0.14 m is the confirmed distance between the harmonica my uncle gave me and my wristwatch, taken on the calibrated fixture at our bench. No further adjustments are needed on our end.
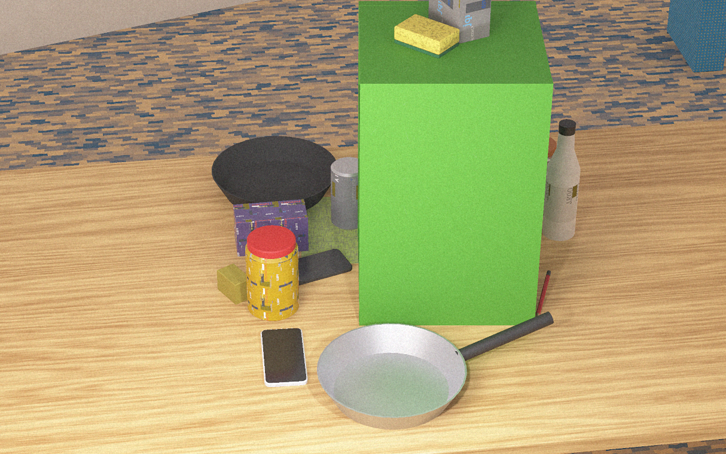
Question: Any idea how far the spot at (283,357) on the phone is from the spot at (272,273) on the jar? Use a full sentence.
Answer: A string stretched from the spot at (283,357) on the phone to the spot at (272,273) on the jar would measure 0.14 m.

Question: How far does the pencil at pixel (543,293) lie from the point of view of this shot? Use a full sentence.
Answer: The z-distance from the camera to the pencil at pixel (543,293) is 2.9 m.

